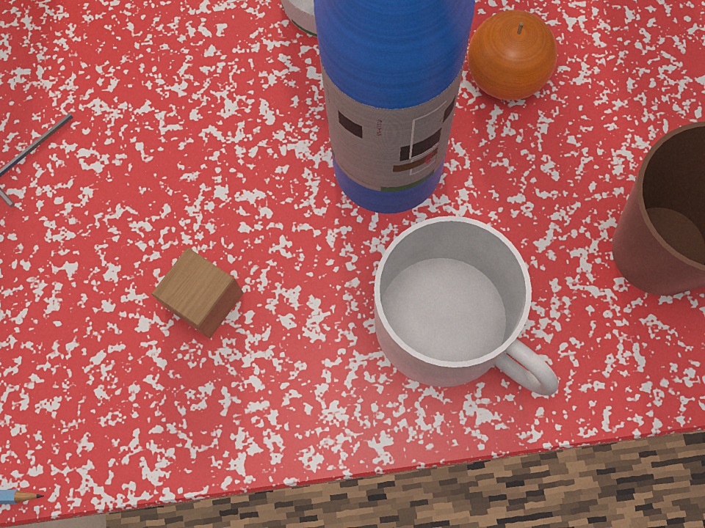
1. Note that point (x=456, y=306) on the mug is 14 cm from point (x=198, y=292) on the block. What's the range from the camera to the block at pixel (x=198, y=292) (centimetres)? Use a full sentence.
The block at pixel (x=198, y=292) has a depth from the camera of 41.7 cm.
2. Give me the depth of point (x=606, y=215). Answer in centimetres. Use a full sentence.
Relative to the camera, point (x=606, y=215) sits at a depth of 45.6 cm.
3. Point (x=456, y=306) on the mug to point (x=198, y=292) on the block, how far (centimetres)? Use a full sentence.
The 3D distance between point (x=456, y=306) on the mug and point (x=198, y=292) on the block comes to 14 cm.
